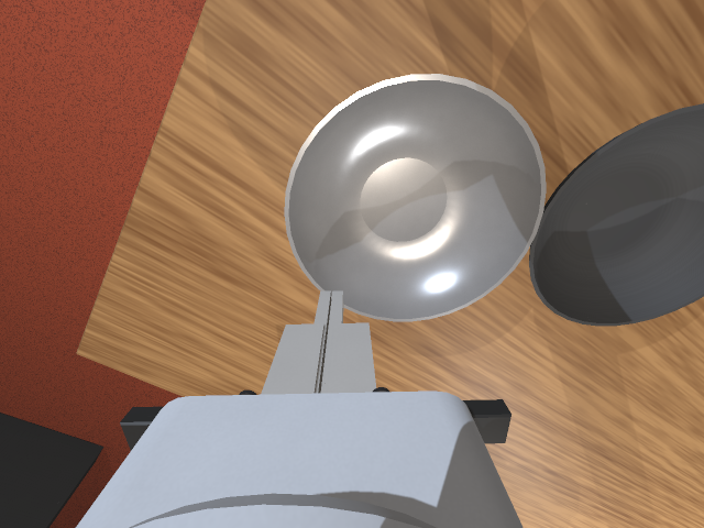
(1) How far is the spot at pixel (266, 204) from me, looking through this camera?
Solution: 0.253 m
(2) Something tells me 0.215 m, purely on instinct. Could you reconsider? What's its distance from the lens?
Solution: 0.253 m
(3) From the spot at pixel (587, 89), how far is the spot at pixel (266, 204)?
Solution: 0.248 m
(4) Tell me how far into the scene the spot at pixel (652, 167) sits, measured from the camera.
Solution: 0.23 m
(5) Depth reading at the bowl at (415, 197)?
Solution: 0.244 m
